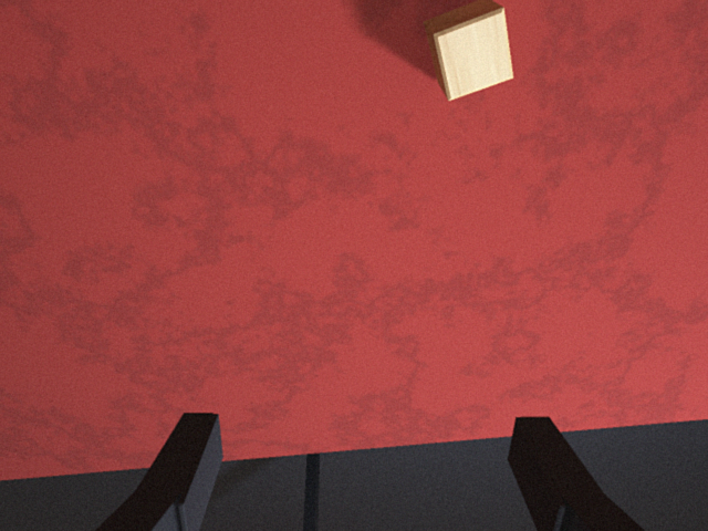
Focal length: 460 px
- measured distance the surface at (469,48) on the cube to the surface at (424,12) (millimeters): 27
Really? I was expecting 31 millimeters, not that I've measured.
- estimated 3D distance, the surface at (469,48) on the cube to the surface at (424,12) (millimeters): 27
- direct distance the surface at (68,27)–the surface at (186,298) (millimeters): 130
